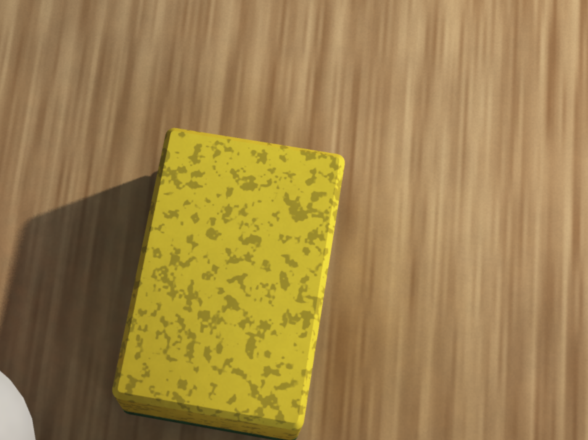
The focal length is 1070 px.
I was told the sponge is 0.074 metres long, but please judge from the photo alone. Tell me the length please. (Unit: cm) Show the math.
Depth ≈ 36.6 cm
Opposite edges: (204, 427), (252, 141)
Size in pixels = √((252 - 204)² + (427 - 141)²) = 290 px
Actual size = depth × size in pixels / focal length = 36.6 × 290 / 1070 = 9.9 cm
